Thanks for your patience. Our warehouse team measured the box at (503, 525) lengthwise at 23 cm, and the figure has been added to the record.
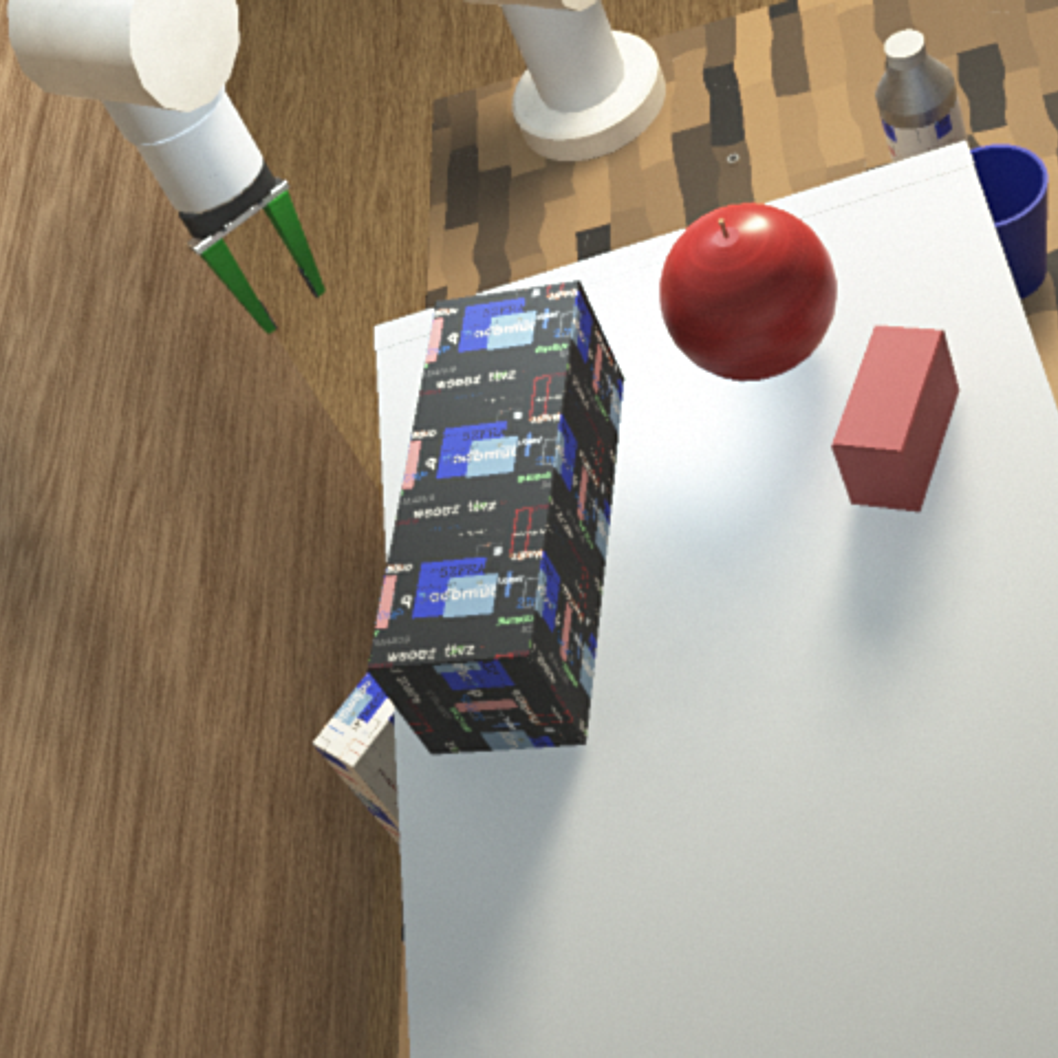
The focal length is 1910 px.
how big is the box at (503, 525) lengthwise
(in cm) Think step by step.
True size = 23.0 cm (given)
Answer: 23.0 cm
